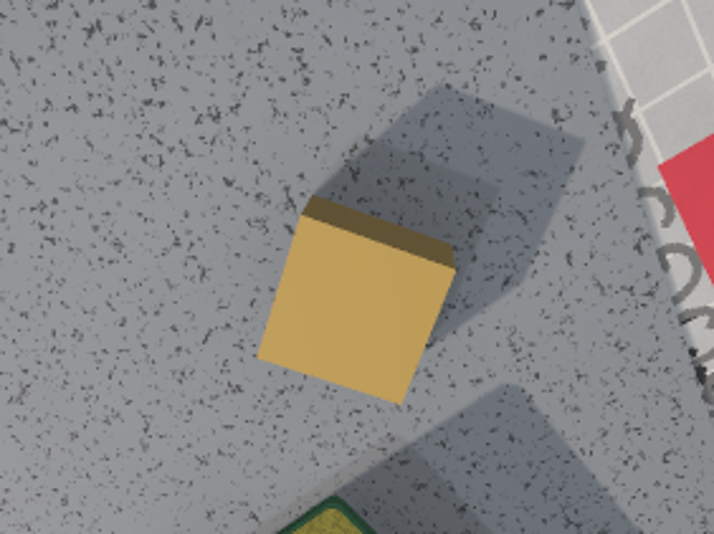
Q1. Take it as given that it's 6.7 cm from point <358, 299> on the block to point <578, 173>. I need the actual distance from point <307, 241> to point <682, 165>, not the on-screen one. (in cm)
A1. roughly 10 cm

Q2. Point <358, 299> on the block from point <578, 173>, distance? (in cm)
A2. 6.7 cm

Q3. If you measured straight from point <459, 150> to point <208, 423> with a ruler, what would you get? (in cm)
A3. roughly 10.9 cm

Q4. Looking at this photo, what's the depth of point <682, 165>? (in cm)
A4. roughly 19.2 cm

